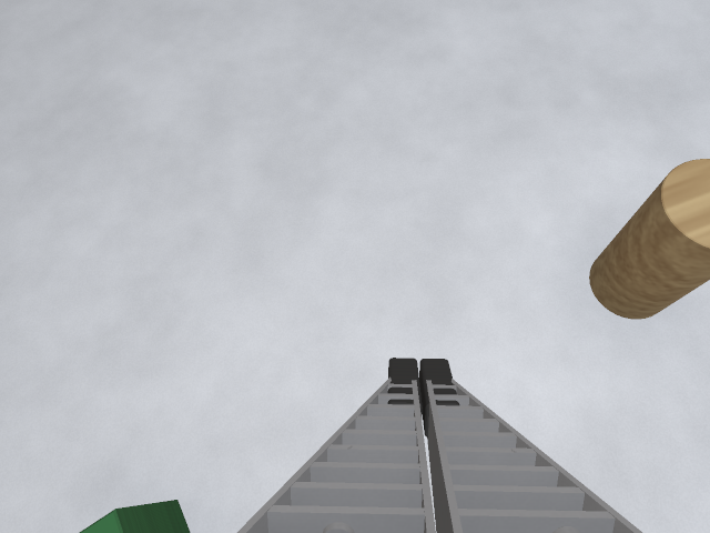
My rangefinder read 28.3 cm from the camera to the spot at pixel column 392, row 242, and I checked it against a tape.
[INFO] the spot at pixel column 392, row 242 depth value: 28.3 cm
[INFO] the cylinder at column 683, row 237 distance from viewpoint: 16.6 cm
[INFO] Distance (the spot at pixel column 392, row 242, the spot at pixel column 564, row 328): 11.7 cm
